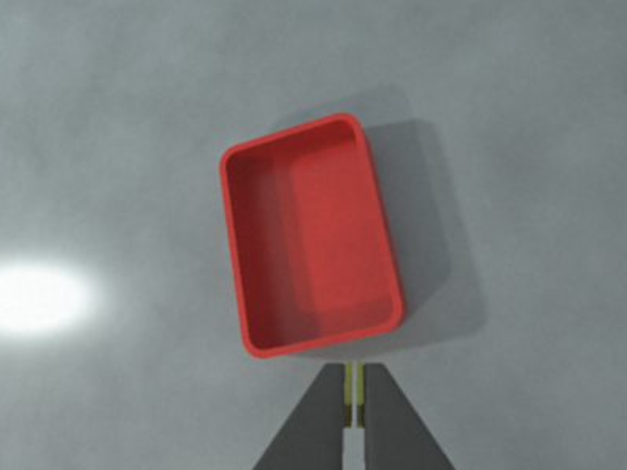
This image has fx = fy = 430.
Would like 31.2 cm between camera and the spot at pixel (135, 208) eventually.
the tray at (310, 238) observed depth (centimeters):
23.8
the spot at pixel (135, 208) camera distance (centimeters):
28.5
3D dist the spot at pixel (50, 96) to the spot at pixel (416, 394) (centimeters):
31.5
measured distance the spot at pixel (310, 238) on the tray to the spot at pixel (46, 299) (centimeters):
17.6
